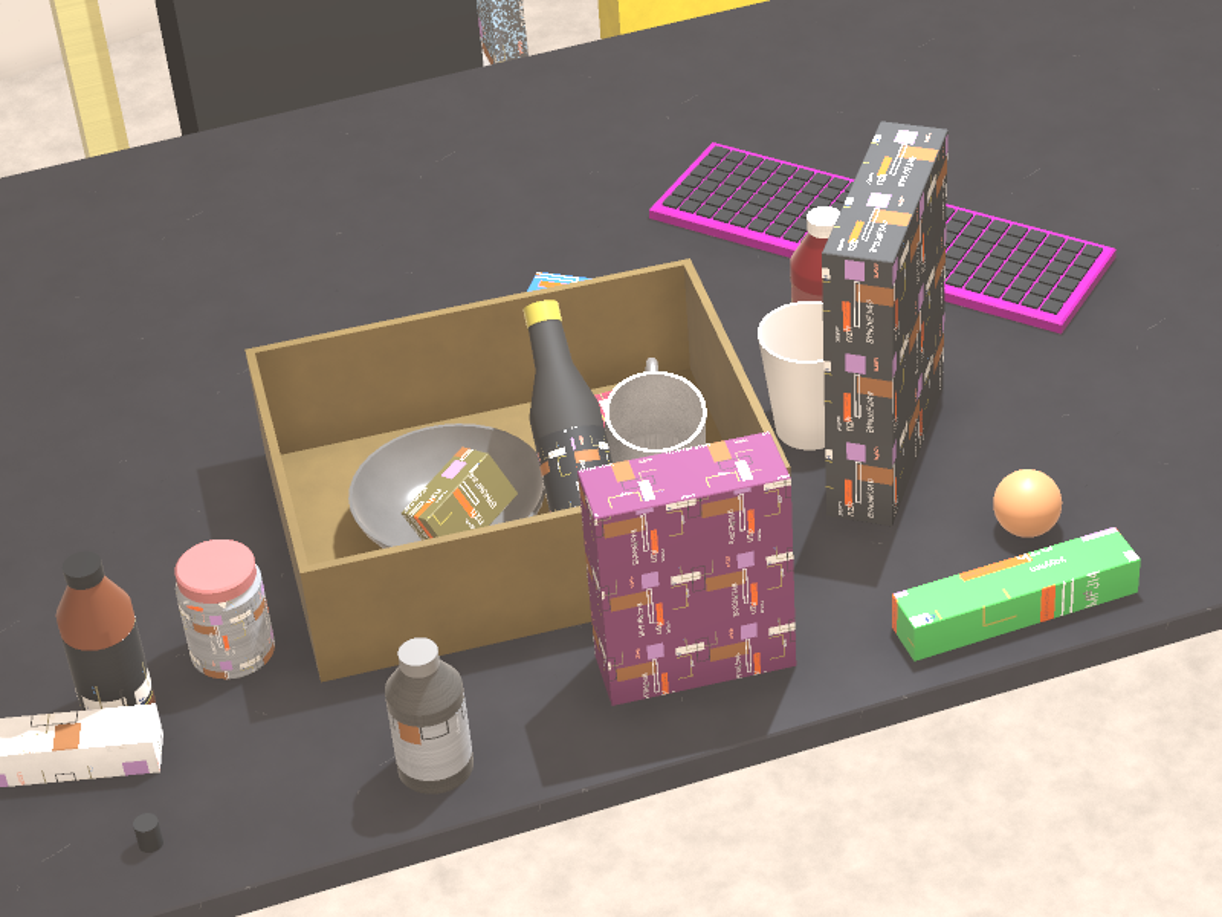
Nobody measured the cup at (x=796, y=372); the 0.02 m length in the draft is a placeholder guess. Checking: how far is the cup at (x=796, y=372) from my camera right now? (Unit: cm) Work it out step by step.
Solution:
Actual size ~ 12.4 cm
Edge pixels: (790, 305), (792, 447)
Size in pixels = sqrt((792 - 790)**2 + (447 - 305)**2) = 142 px
Focal length ~ 2670 px
Depth = focal length * actual size / size in pixels = 2670 * 12.4 / 142 = 233.2 cm
